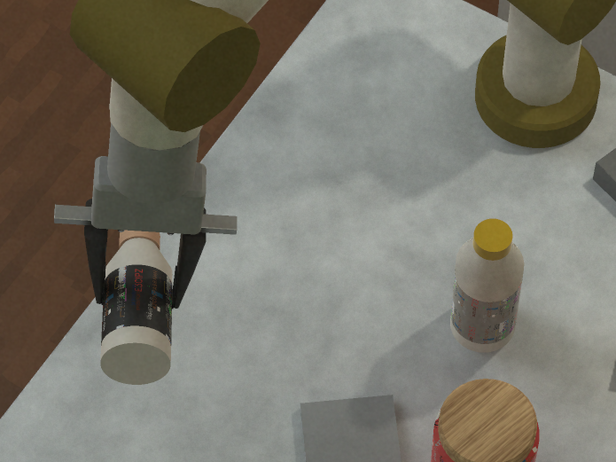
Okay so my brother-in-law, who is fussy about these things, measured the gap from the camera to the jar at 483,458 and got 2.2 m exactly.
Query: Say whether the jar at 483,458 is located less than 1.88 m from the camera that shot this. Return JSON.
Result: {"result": false}
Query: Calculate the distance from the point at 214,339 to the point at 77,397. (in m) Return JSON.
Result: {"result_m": 0.17}
